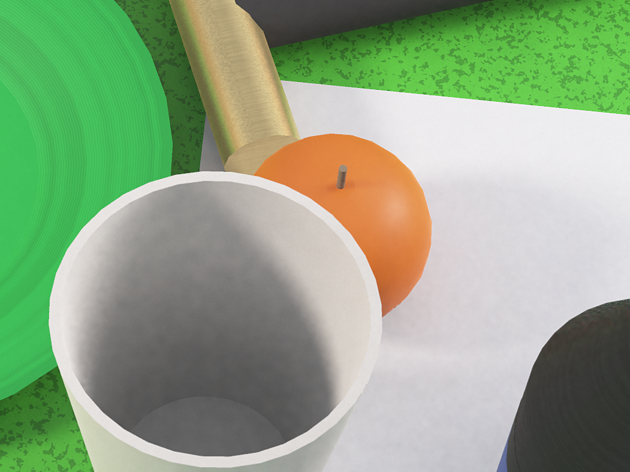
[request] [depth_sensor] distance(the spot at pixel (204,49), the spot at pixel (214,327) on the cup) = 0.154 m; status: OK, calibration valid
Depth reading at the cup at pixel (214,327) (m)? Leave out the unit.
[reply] 0.934
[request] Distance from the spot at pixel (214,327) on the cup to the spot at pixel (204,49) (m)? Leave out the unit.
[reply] 0.154
